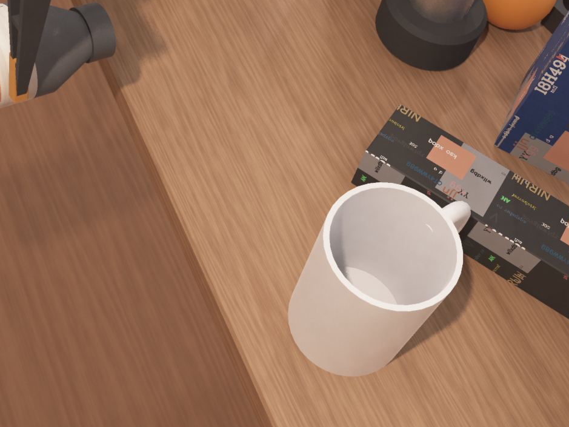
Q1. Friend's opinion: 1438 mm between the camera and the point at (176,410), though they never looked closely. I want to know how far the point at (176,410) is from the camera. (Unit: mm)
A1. Approx. 1151 mm

